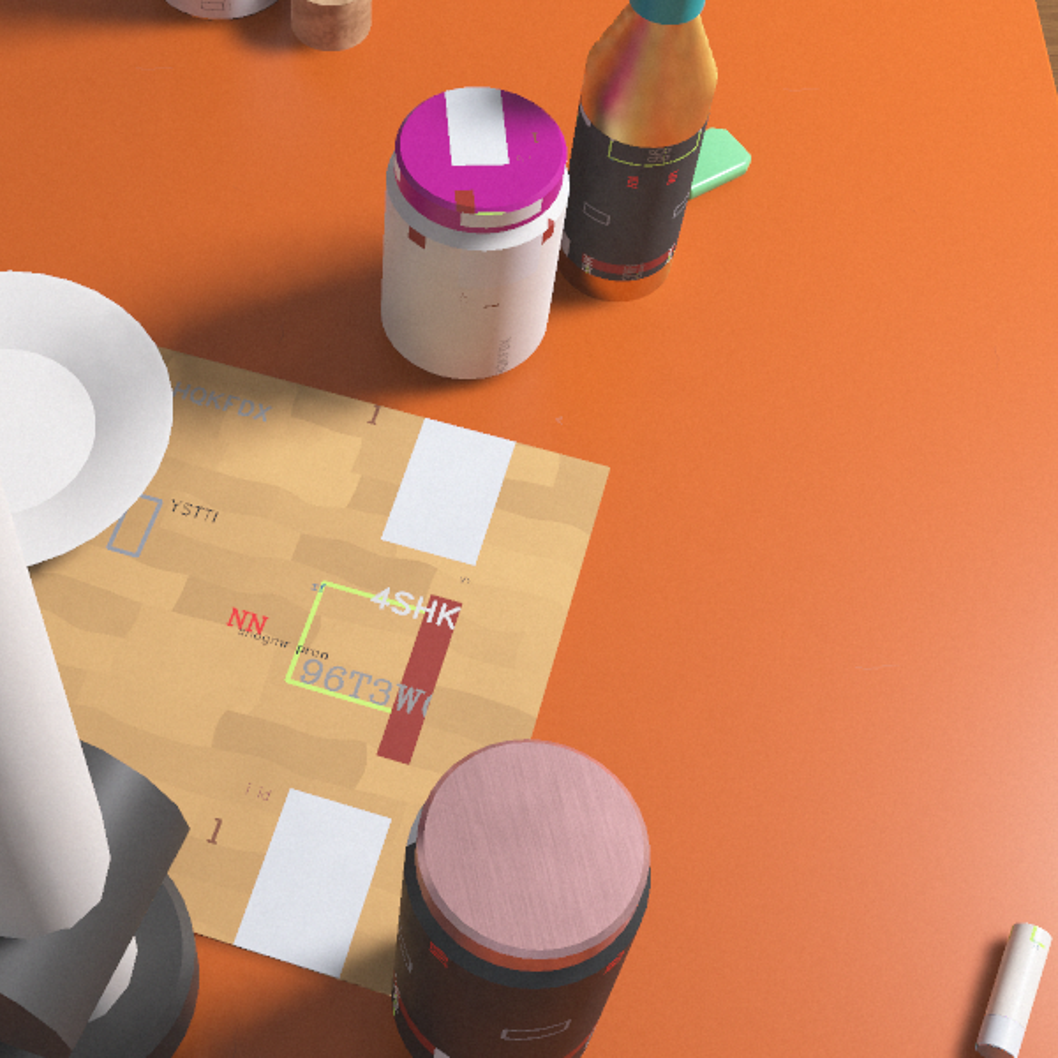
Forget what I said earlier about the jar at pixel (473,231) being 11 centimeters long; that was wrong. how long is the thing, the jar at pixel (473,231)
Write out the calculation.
Depth ≈ 77.0 cm
Opposite edges: (466, 378), (483, 86)
Span in the image = √((483 − 466)² + (378 − 86)²) = 292 px
Focal length ≈ 1820 px
Physical span = depth × span in the image / focal length = 77.0 × 292 / 1820 = 12.4 cm
